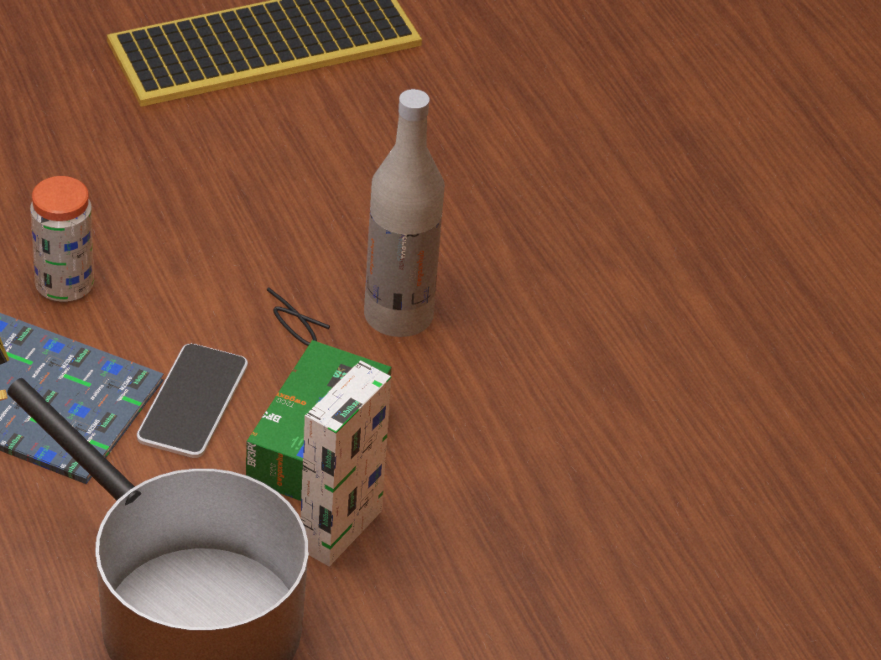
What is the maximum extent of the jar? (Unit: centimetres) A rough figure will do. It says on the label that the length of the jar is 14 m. About 14 cm, going by the photo. Is 14 m a typo?
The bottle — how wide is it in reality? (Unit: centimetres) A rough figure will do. 7 cm
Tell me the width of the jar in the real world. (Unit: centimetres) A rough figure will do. 6 cm
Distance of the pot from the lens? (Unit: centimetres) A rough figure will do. 263 cm
